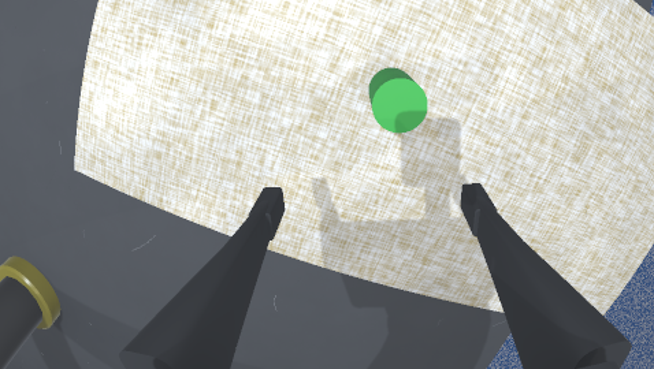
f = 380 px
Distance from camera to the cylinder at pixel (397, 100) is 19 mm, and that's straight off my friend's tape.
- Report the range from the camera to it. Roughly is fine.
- That 19 mm doesn't fit this picture. I'd estimate 19 cm.
